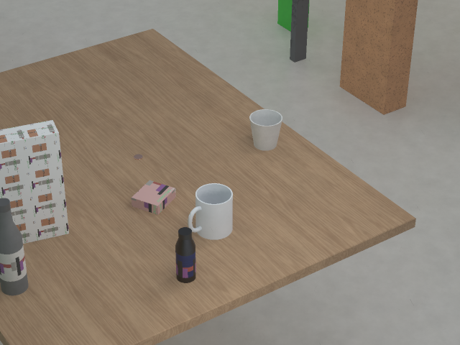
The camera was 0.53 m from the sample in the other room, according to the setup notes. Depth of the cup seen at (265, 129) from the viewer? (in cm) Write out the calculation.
True size ≈ 11.2 cm
Edges: (265, 109), (265, 150)
Size in pixels = 150 - 109 = 41 px
Focal length ≈ 1050 px
Distance from the camera = focal length × true size / size in pixels = 1050 × 11.2 / 41 = 286.8 cm
